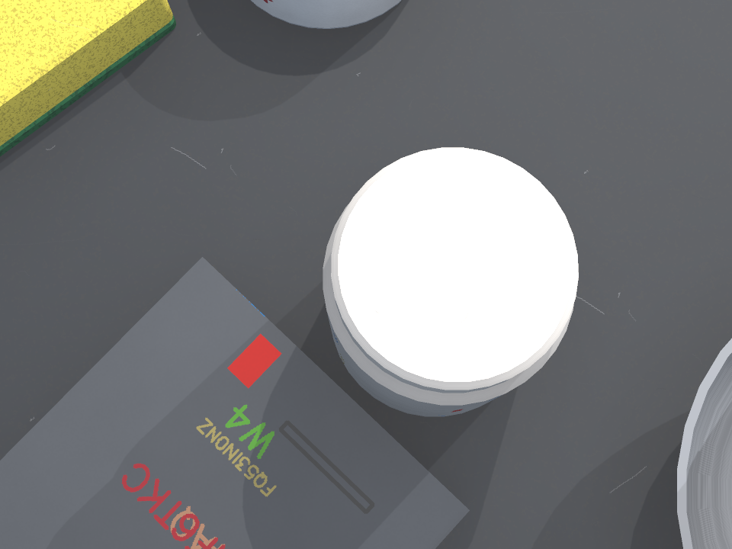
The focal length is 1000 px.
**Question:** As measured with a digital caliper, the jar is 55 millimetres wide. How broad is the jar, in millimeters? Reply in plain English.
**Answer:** 55 millimetres

